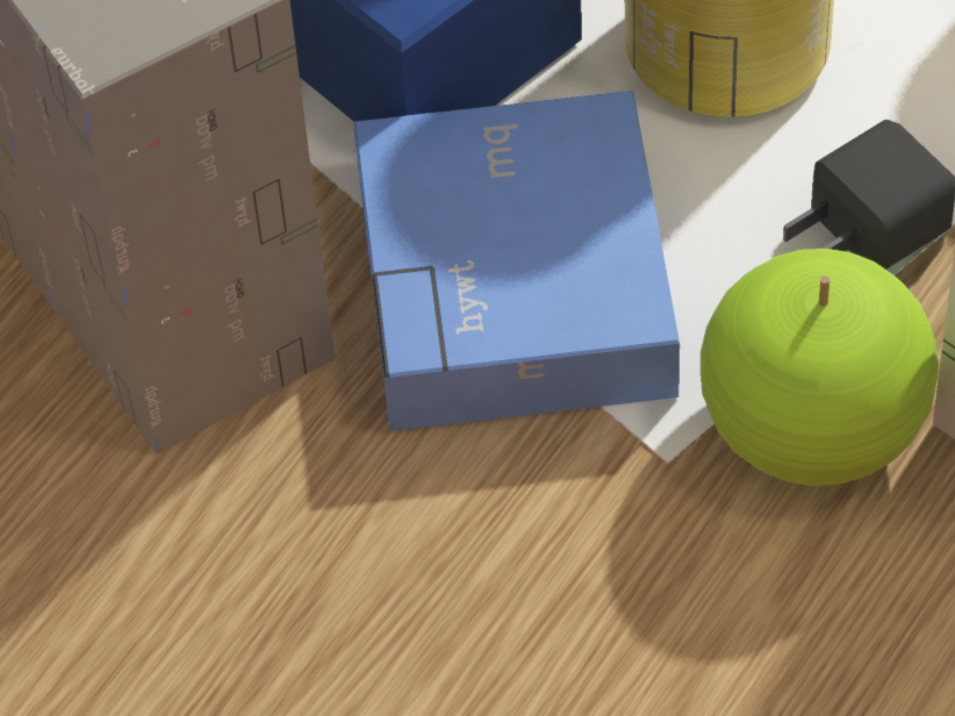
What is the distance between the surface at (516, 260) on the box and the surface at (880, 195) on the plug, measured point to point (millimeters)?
About 104 mm
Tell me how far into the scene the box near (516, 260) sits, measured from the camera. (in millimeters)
About 925 mm
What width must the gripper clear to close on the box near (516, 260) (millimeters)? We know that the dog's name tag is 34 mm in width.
About 80 mm
